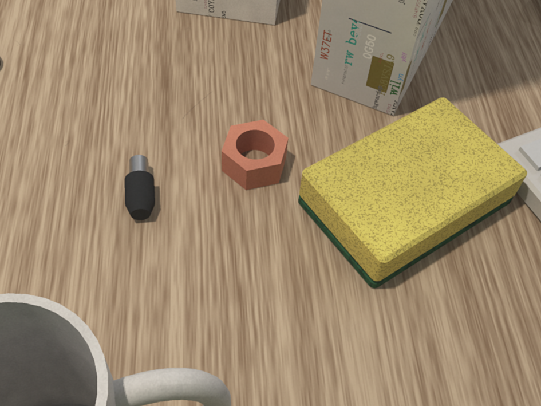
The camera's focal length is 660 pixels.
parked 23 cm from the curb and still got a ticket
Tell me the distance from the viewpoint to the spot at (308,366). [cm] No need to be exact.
about 30 cm
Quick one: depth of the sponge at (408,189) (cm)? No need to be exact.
about 33 cm
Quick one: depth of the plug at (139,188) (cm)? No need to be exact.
about 33 cm
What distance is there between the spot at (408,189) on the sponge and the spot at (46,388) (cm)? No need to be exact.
about 19 cm
